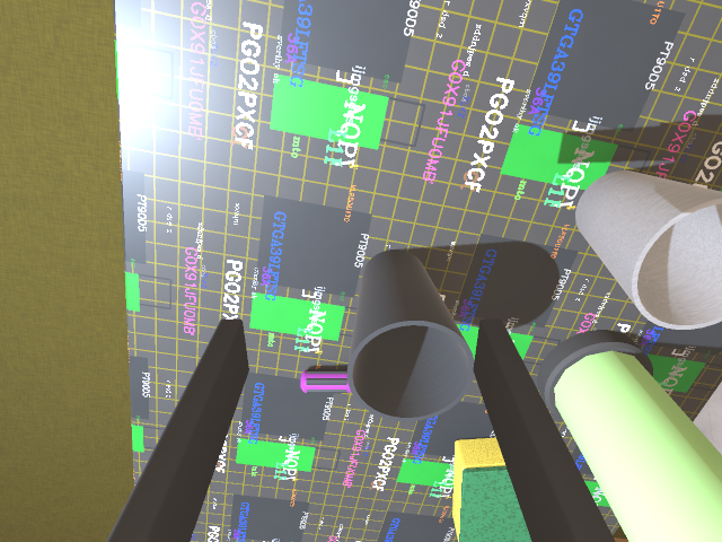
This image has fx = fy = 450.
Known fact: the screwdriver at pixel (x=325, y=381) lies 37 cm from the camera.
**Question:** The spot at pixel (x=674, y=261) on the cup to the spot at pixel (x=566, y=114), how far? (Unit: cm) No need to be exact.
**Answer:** approximately 12 cm

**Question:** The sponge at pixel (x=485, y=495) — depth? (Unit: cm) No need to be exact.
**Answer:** approximately 41 cm

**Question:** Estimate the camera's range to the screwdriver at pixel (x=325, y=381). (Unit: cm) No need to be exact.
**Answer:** 37 cm

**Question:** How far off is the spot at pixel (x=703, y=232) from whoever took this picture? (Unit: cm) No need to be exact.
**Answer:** approximately 28 cm

